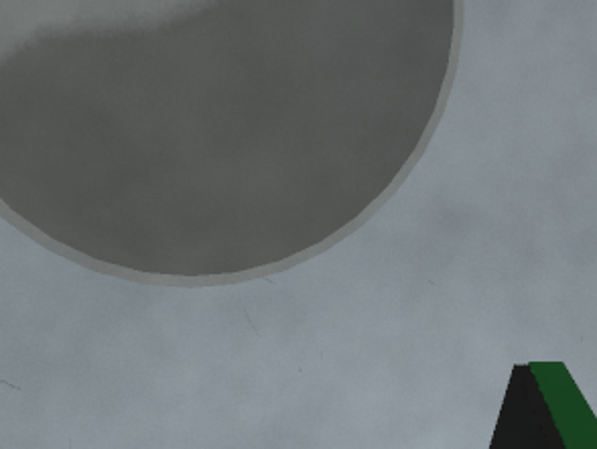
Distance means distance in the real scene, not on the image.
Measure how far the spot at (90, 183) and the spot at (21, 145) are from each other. Roughly 2.2 cm.
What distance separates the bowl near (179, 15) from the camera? The depth is 22.4 cm.
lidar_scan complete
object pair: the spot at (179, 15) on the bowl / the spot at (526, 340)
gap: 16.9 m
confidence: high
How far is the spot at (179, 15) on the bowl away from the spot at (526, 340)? About 16.9 cm, going by the photo. Is 16.9 m a typo?
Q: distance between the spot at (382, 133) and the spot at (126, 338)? Straight line: 10.1 cm.
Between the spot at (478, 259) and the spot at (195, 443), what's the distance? ~11.6 cm
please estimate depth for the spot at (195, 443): The spot at (195, 443) sits about 25 cm away.
